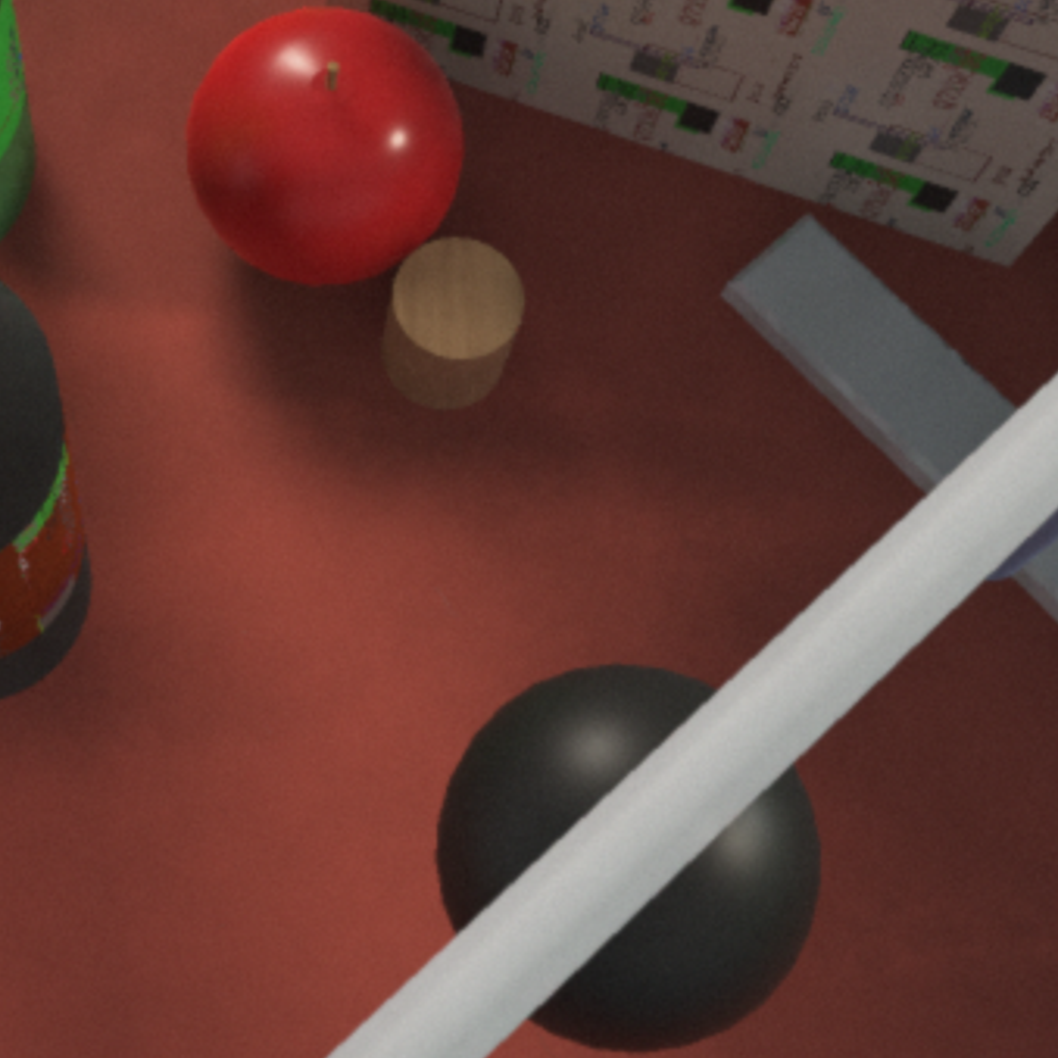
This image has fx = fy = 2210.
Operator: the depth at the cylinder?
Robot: Its depth is about 21 inches.
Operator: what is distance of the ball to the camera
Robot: Its depth is about 12 inches.
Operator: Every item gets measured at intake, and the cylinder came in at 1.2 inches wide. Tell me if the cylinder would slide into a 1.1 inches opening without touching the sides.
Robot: No
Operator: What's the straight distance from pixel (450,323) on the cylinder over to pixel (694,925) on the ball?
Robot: It comes to 9.8 inches.
